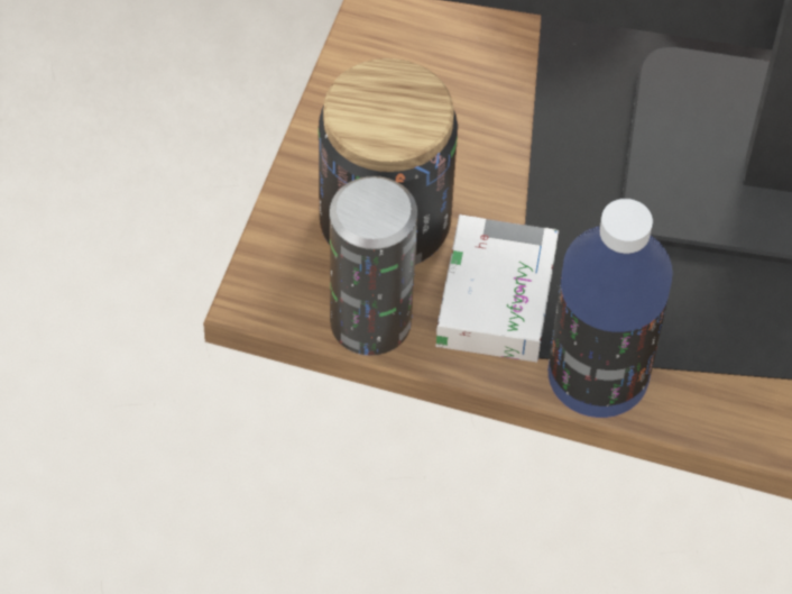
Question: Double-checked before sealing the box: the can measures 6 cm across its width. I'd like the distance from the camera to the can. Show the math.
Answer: Actual size ≈ 6.0 cm (given)
Opposite edges: (330, 266), (414, 266)
Size in pixels = 414 − 330 = 84 px
Focal length ≈ 2240 px
Depth = focal length × actual size ÷ size in pixels = 2240 × 6.0 ÷ 84 = 160.0 cm
